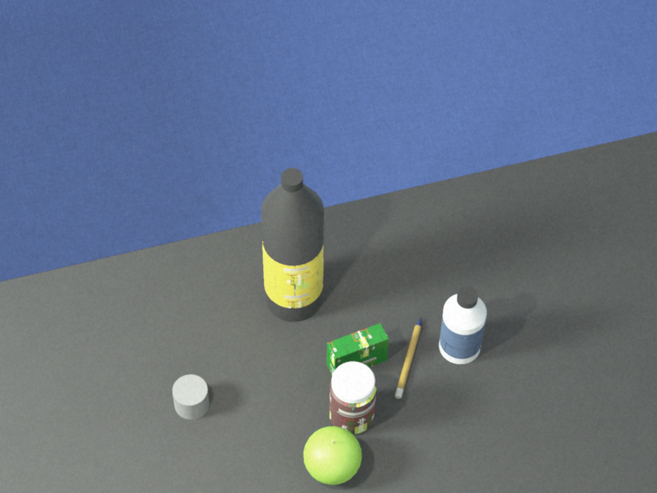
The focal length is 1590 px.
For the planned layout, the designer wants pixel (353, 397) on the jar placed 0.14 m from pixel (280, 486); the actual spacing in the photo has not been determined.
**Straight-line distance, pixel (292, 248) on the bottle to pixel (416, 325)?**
0.26 m

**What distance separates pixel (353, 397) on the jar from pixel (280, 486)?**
0.17 m

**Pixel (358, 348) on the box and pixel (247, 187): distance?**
1.18 m

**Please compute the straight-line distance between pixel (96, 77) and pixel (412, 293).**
1.4 m

